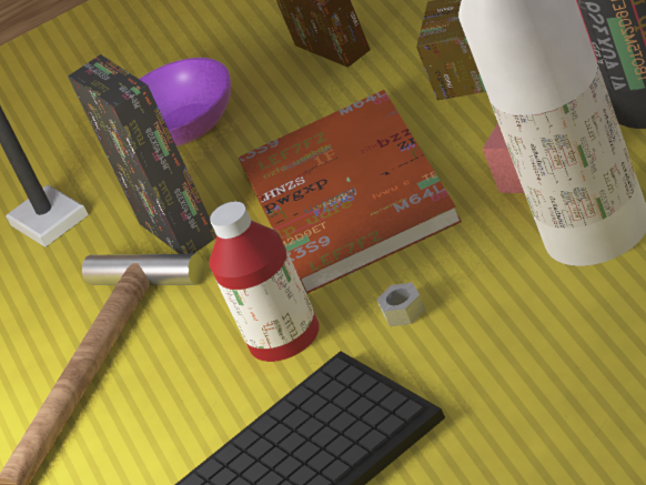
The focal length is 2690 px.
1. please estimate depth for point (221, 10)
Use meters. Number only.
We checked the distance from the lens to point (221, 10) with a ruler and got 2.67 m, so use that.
2.67
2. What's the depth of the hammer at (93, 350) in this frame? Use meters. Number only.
2.26
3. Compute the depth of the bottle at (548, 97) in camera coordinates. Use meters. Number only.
2.06
